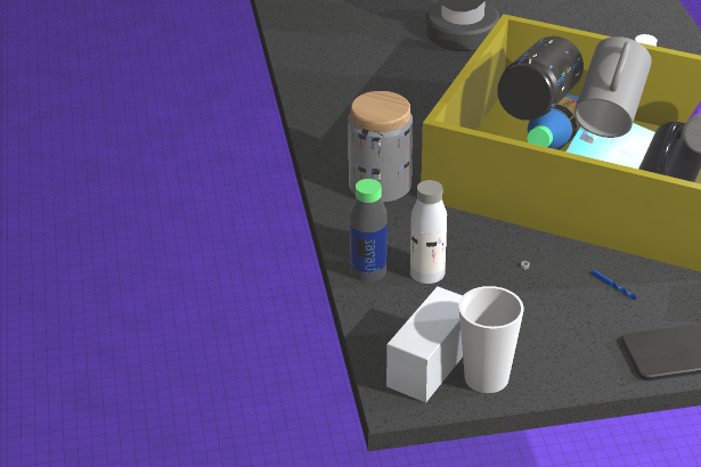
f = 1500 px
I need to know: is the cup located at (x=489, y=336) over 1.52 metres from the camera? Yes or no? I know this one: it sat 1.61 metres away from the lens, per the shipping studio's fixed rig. yes
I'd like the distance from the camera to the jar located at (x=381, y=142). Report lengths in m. 1.89
